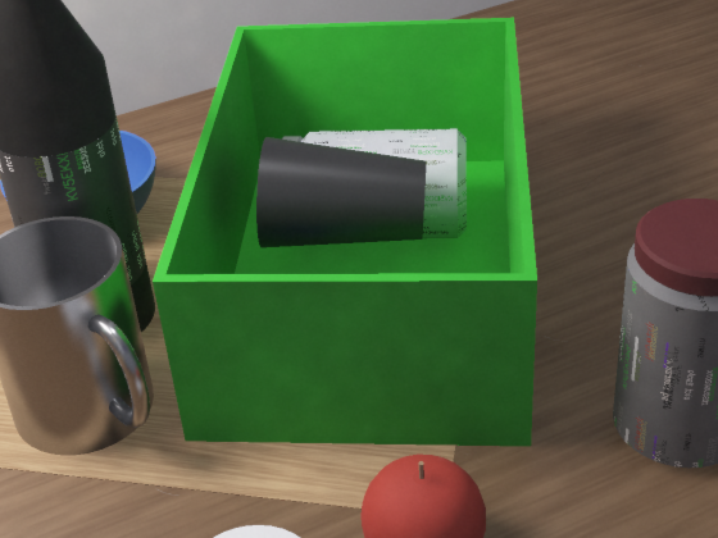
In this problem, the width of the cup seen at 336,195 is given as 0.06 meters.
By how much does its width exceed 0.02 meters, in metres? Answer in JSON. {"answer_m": 0.04}
